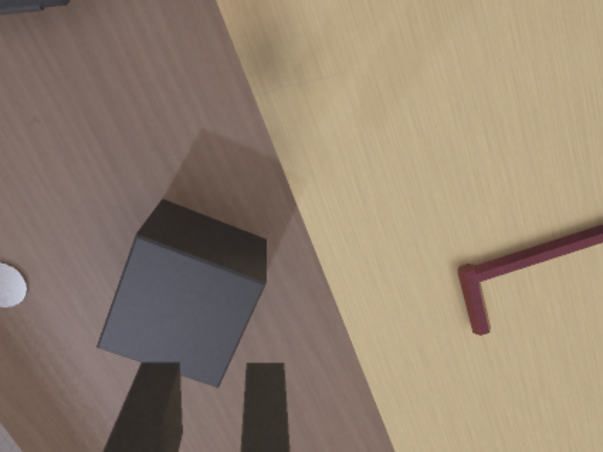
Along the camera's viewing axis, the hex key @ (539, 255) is 193 mm out.
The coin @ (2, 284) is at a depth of 190 mm.
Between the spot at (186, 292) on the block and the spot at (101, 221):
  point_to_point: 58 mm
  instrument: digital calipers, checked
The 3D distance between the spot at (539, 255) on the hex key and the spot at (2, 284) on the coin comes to 209 mm.
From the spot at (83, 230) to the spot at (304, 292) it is 90 mm.
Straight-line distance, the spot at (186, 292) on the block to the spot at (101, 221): 58 mm.
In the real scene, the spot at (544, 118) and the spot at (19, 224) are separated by 199 mm, point to point.
